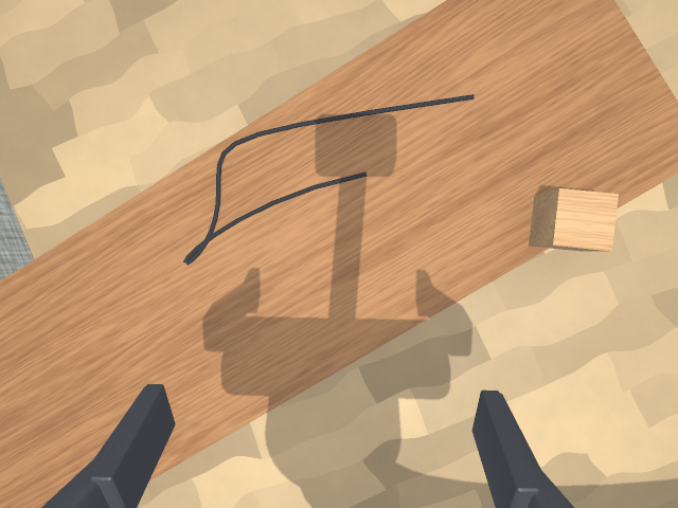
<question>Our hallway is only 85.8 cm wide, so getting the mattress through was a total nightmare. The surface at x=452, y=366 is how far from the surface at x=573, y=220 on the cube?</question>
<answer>14 cm</answer>
